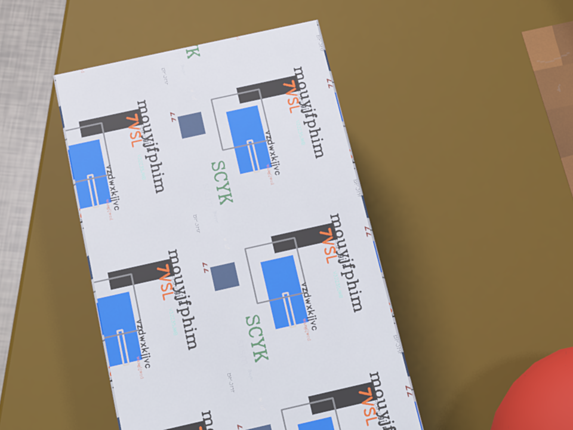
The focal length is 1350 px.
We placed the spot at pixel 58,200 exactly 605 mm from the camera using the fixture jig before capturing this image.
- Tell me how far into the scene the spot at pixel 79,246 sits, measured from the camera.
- 598 mm
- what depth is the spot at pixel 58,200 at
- 605 mm
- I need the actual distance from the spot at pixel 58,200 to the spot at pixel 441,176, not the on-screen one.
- 171 mm
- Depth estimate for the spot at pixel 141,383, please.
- 504 mm
